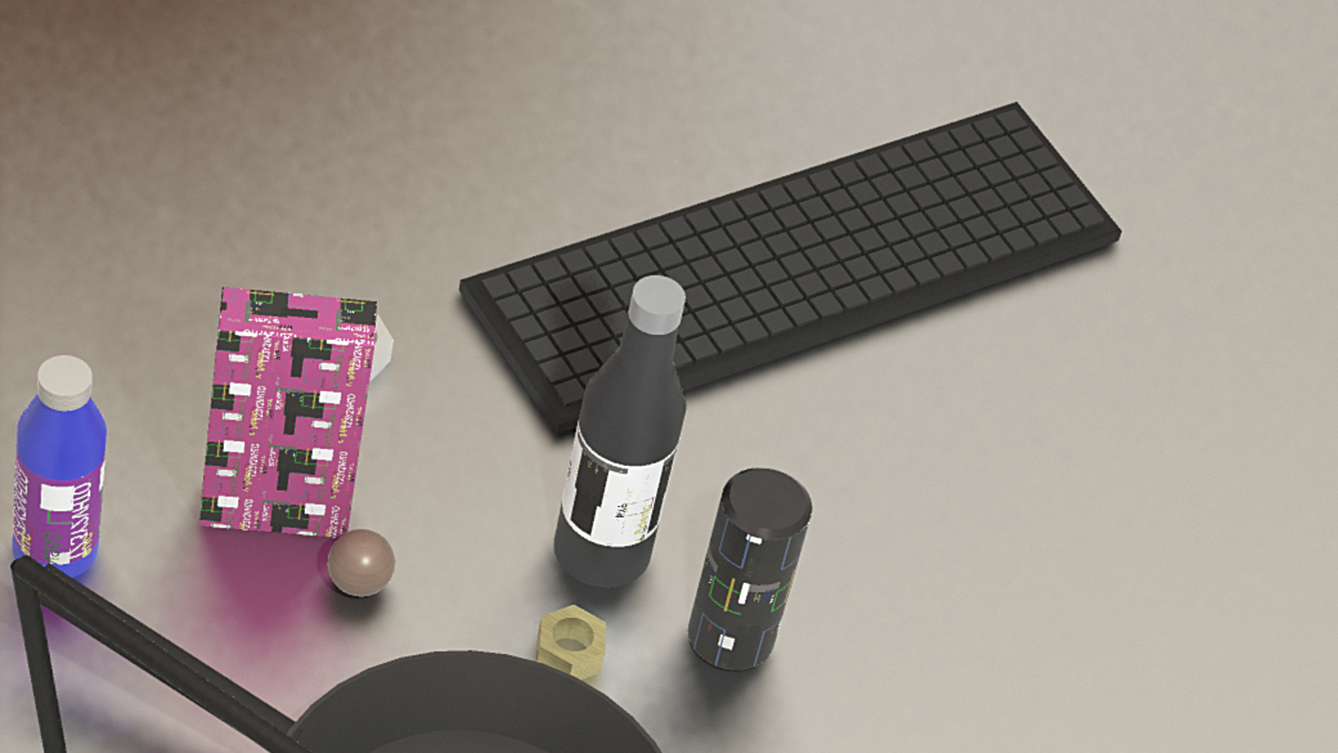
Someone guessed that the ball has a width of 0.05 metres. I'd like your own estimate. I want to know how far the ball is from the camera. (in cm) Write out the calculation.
Physical size ≈ 3.8 cm
Opposite edges: (328, 562), (394, 562)
Apparent size = 394 - 328 = 66 px
Focal length ≈ 3910 px
Depth = focal length · physical size / apparent size = 3910 · 3.8 / 66 = 225.1 cm
